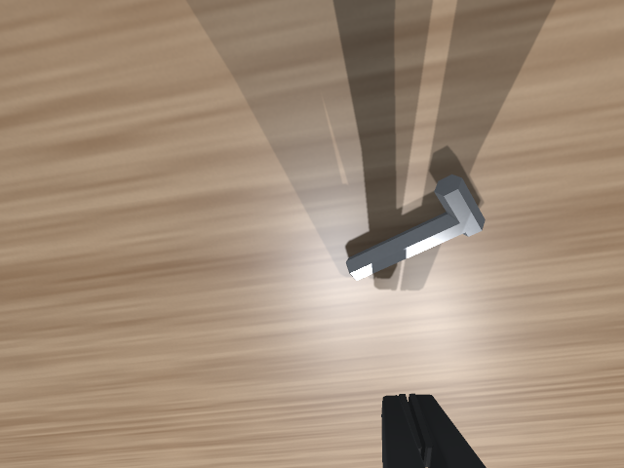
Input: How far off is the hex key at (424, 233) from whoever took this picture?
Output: Relative to the camera, the hex key at (424, 233) sits at a depth of 106 mm.
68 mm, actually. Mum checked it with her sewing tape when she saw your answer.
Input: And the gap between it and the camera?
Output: Along the camera's viewing axis, the hex key at (424, 233) is 68 mm out.
